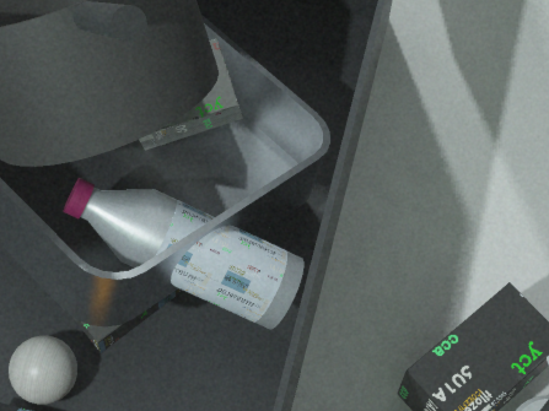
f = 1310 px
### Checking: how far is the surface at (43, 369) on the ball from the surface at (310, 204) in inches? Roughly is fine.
~11 inches.

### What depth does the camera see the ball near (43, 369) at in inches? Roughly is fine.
~42 inches.

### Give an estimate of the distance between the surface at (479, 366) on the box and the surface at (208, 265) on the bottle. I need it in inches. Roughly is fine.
~9 inches.

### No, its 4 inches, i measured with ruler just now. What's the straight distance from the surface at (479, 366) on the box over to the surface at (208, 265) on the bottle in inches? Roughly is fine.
4 inches.

